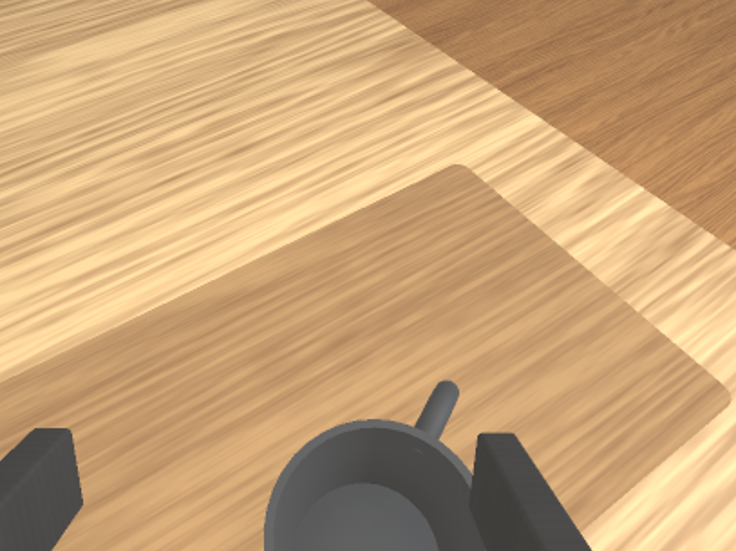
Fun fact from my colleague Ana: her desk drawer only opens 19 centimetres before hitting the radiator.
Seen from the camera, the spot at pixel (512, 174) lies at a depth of 36.6 centimetres.
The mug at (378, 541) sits 21 centimetres from the camera.
